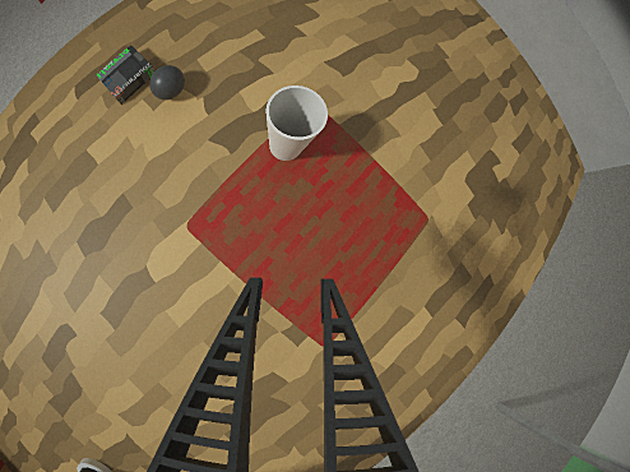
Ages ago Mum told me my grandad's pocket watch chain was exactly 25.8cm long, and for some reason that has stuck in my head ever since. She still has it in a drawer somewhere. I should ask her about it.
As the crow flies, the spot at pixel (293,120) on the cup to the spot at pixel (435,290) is 34.9cm.
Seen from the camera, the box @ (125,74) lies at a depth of 31.6cm.
